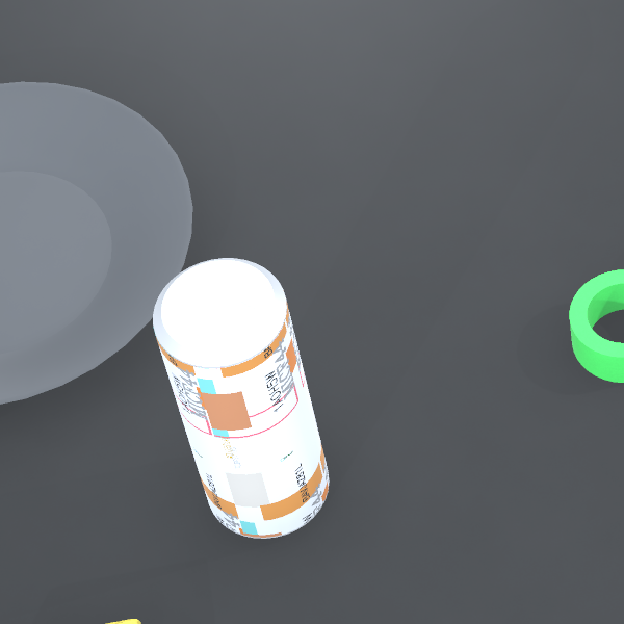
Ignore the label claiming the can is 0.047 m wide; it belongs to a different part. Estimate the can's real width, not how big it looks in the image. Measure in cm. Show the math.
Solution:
Depth ≈ 102.9 cm
Opposite edges: (181, 413), (305, 382)
Size in pixels = √((305 - 181)² + (413 - 382)²) = 128 px
Focal length ≈ 2560 px
Physical size = depth × size in pixels / focal length = 102.9 × 128 / 2560 = 5.1 cm
